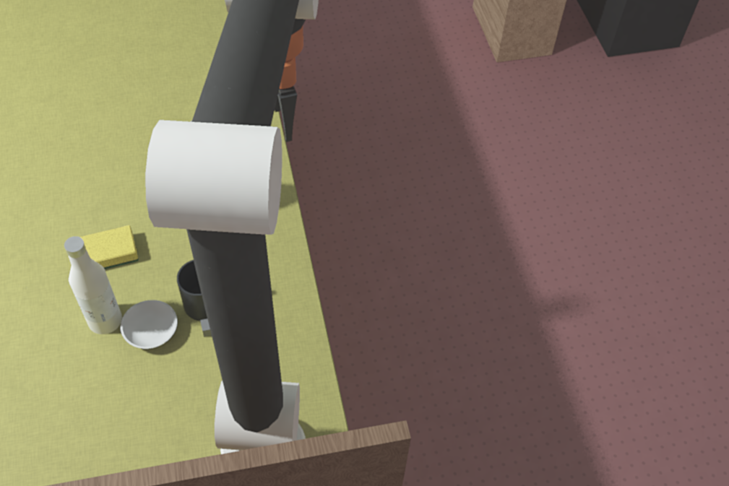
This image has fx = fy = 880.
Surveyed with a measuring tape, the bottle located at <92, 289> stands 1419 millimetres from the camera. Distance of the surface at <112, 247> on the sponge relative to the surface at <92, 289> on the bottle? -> Approximately 196 millimetres.
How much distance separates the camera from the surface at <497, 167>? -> Approximately 2646 millimetres.
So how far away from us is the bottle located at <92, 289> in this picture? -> 1419 millimetres.
